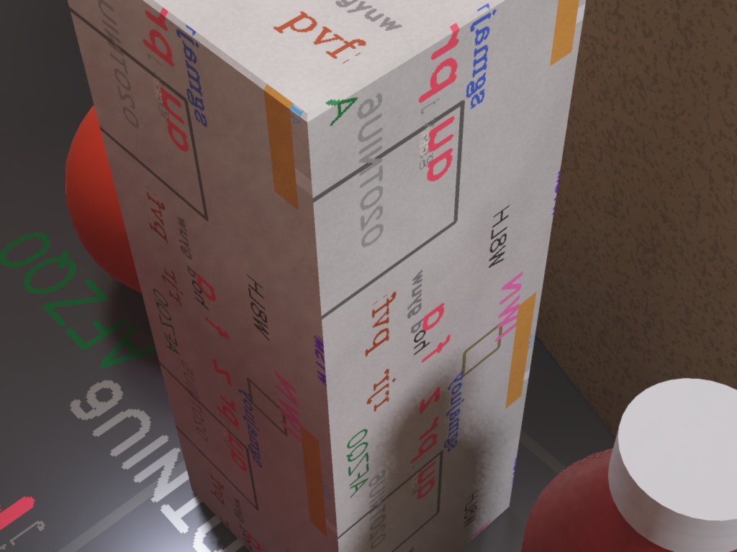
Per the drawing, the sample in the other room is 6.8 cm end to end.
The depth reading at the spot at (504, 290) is 27 cm.
